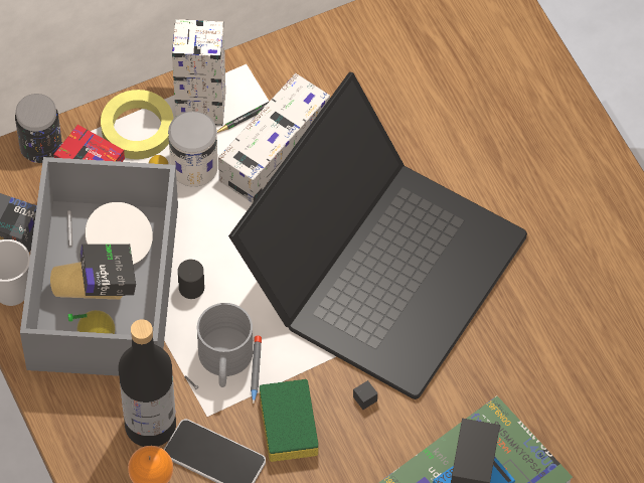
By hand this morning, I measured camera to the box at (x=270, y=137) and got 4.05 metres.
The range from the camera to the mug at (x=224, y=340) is 3.95 metres.
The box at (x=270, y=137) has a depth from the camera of 4.05 metres.
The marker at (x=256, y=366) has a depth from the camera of 3.92 metres.
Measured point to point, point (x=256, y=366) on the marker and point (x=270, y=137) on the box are 0.37 metres apart.
